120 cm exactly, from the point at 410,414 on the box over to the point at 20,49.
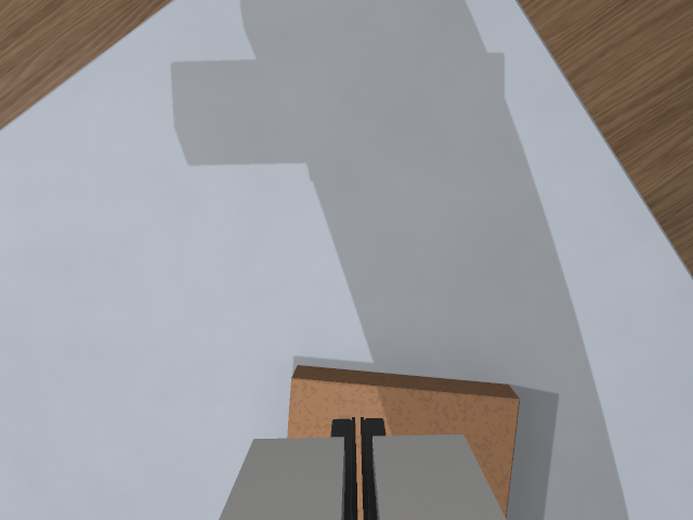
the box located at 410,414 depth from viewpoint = 30 cm
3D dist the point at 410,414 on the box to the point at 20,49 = 120 cm
